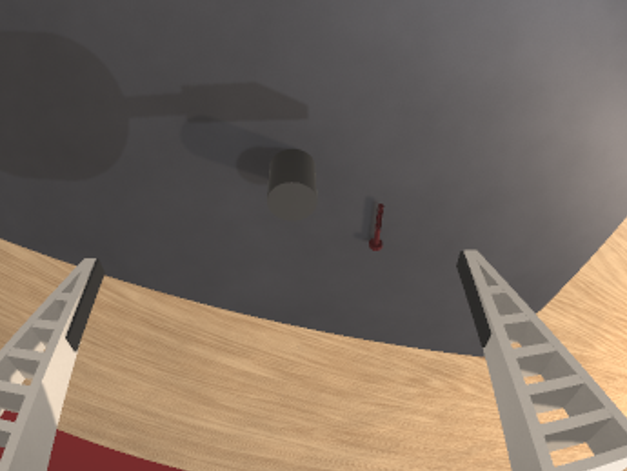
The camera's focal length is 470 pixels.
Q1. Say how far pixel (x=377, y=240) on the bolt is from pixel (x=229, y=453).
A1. 352 millimetres

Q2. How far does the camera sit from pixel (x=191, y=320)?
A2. Roughly 294 millimetres.

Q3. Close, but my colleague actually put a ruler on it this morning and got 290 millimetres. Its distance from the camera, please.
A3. Using the given value, 290 millimetres.

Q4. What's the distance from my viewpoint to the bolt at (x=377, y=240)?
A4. It's 233 millimetres away.

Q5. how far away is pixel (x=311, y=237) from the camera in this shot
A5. The depth is 237 millimetres.

